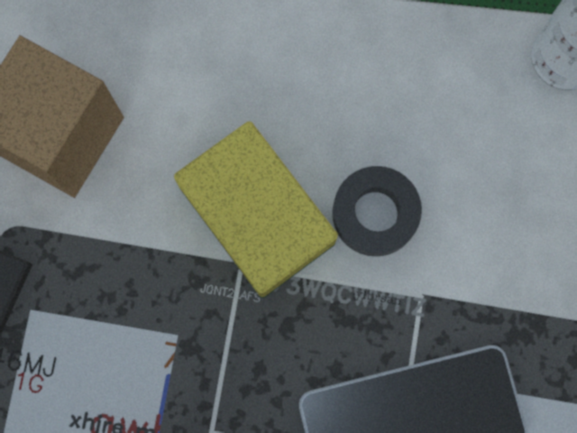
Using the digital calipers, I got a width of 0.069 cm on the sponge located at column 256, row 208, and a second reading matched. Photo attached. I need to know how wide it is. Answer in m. It looks closer to 0.069 m, so I'd double-check that 0.069 cm.
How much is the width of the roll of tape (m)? 0.065 m
